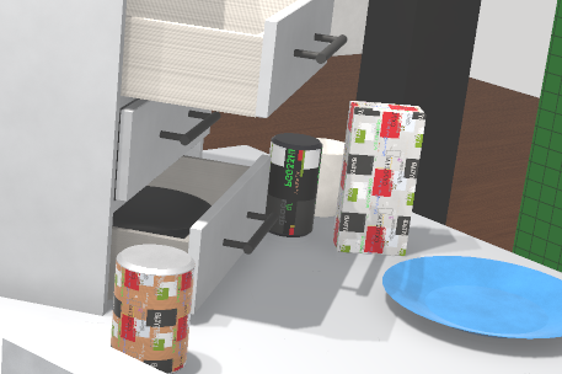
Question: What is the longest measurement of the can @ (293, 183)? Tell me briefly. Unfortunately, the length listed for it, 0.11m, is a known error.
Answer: I make the can @ (293, 183) about 0.13m.

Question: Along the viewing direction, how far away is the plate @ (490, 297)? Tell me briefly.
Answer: Somewhere near 1.5m.

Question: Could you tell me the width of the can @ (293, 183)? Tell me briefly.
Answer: About 0.06m.

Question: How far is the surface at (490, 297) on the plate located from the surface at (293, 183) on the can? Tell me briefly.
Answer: 0.29m or so.

